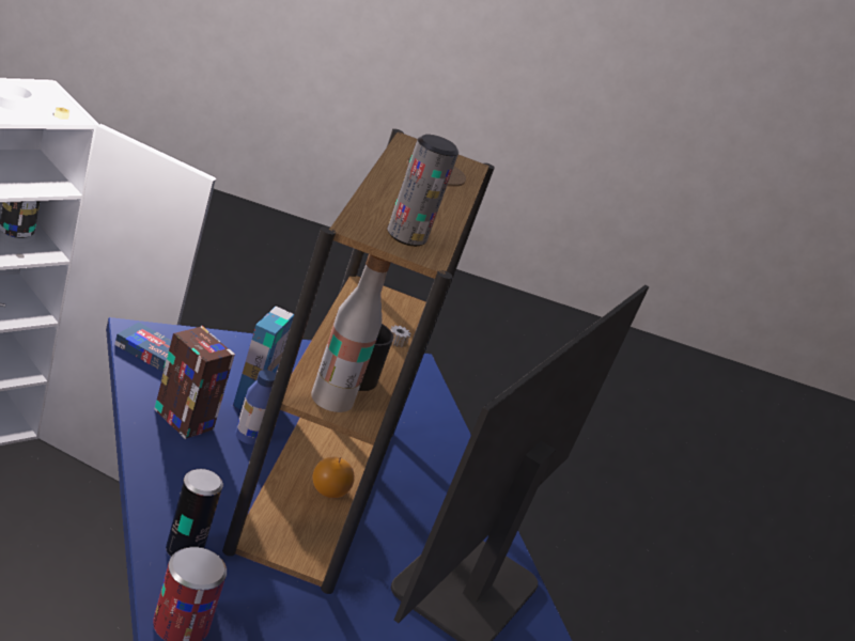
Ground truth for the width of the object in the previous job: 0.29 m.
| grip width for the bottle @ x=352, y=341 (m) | 0.06 |
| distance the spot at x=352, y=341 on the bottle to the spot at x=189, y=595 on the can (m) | 0.38 |
